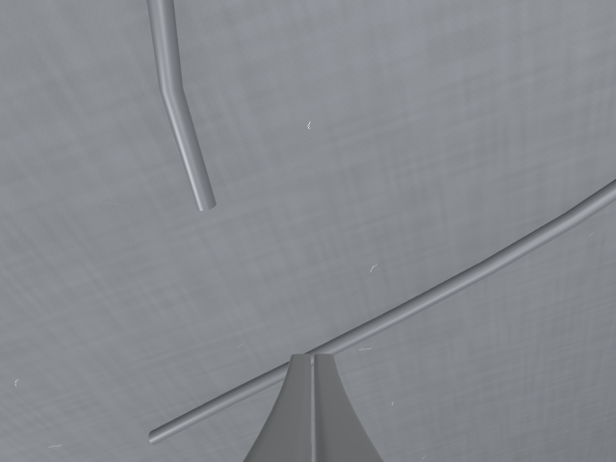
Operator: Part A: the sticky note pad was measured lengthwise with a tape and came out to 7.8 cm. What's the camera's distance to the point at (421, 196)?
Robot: The distance between the lens and the point at (421, 196) is 14.1 cm.
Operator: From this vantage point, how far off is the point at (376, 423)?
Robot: The point at (376, 423) is at a depth of 21.1 cm.
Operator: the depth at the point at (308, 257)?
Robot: The camera sees the point at (308, 257) at a depth of 14.8 cm.
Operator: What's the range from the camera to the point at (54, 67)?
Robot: Relative to the camera, the point at (54, 67) sits at a depth of 10.5 cm.
